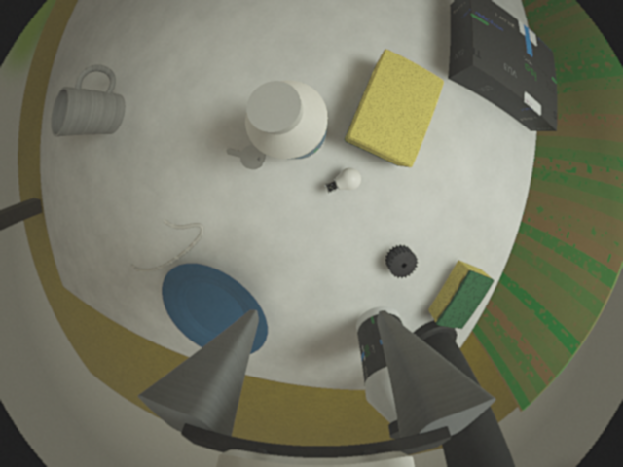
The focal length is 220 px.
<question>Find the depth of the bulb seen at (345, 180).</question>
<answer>20.8 cm.</answer>
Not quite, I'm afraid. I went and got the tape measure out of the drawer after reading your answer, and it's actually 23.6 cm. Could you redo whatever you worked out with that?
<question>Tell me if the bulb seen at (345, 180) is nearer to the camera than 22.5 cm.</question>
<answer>No.</answer>
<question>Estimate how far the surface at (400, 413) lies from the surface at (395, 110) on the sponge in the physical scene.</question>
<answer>24.6 cm.</answer>
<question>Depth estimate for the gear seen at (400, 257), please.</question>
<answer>26.2 cm.</answer>
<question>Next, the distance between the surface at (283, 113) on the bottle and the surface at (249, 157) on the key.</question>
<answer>15 cm.</answer>
